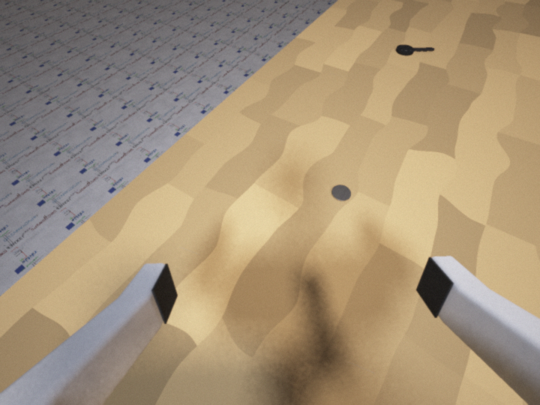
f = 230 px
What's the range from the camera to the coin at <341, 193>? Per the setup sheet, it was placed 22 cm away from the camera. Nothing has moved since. Using the given value, 22 cm.
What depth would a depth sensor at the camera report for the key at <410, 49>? It's 35 cm away.
